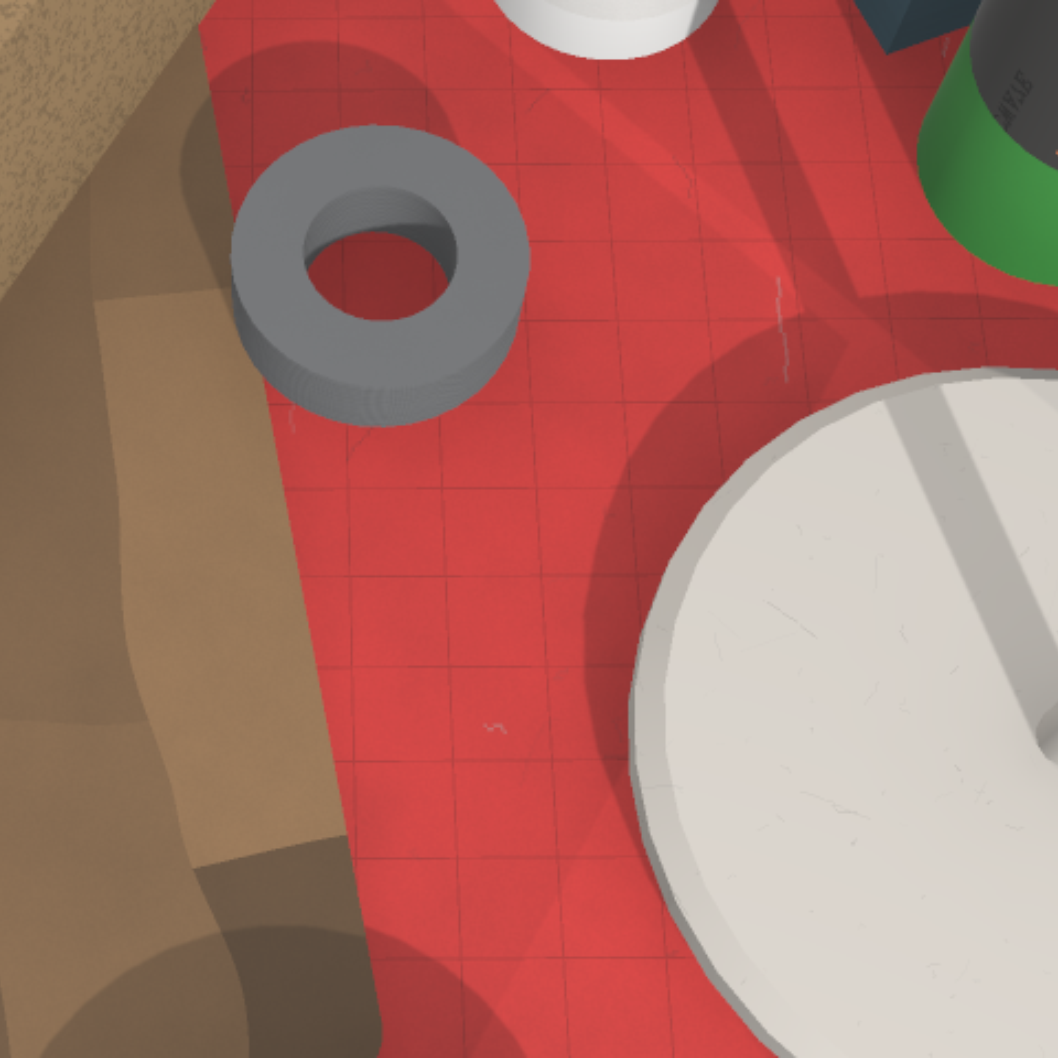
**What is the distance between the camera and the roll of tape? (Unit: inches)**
18.1

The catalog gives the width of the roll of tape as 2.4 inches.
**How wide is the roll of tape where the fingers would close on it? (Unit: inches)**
2.4

